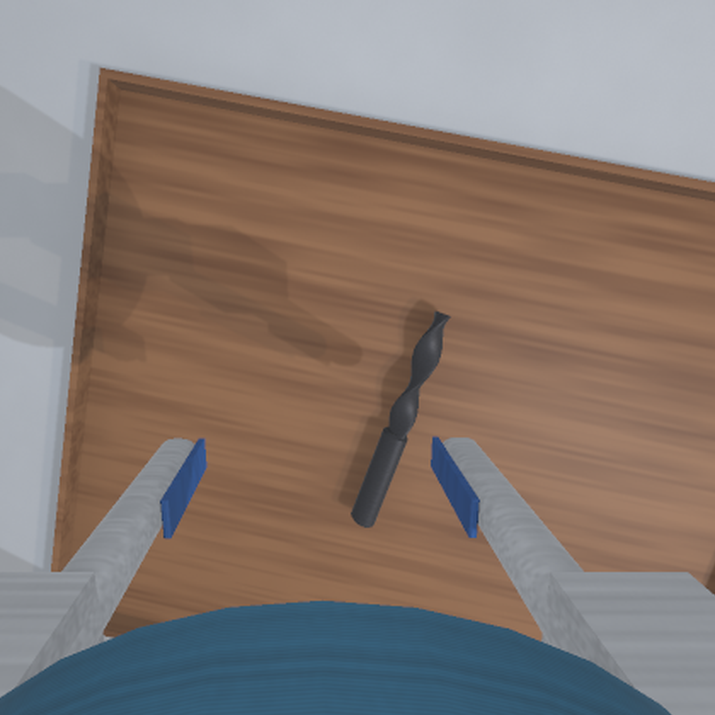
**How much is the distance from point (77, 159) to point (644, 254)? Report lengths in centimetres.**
23.5

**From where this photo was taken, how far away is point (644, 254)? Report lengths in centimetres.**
16

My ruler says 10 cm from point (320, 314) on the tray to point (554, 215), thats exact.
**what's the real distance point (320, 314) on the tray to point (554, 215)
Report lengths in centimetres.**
10

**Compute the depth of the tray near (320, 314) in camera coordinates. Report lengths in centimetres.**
15.5

